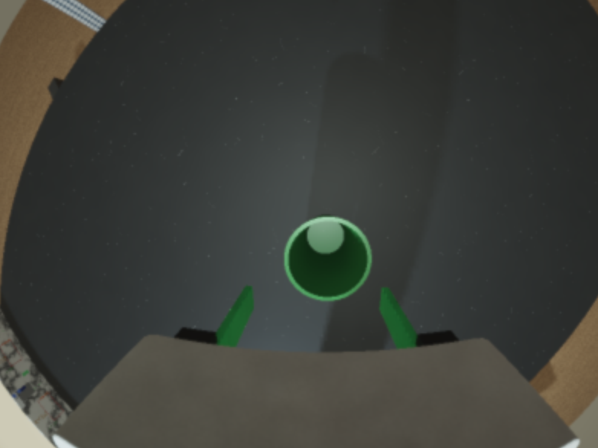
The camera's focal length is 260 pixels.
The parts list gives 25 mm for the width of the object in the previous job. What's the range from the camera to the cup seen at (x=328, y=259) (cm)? 28.3
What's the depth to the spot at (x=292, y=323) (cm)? 32.2
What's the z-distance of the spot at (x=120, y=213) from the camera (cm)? 32.1
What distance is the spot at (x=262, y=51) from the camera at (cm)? 27.4
